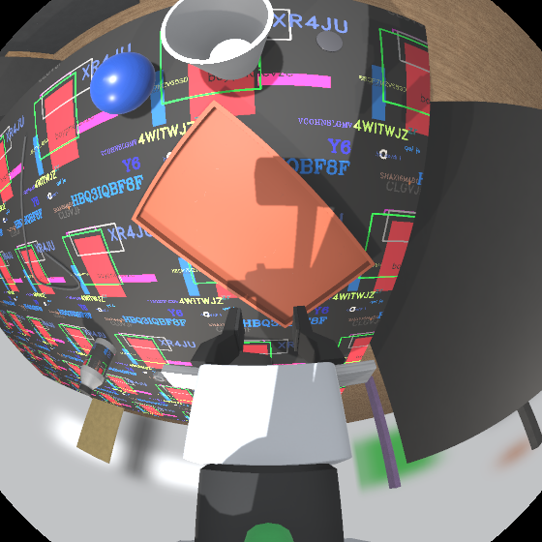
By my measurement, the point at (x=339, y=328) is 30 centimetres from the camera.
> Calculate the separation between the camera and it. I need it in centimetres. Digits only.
30
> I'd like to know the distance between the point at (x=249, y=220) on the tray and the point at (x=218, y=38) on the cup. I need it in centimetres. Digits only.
17.3
